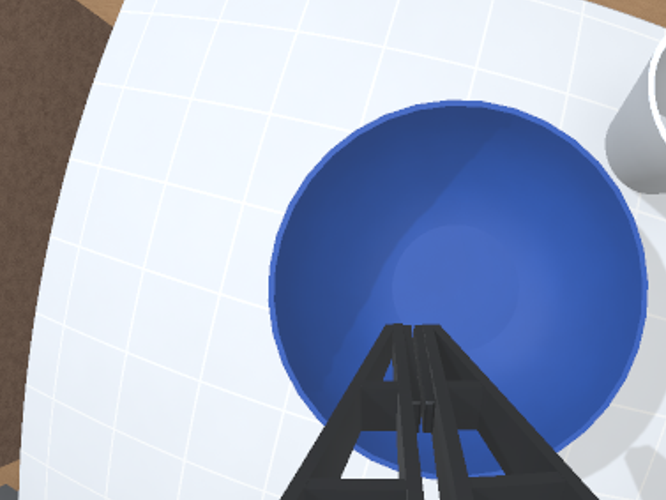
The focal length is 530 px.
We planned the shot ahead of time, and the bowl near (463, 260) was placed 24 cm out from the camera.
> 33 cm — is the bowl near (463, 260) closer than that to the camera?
yes
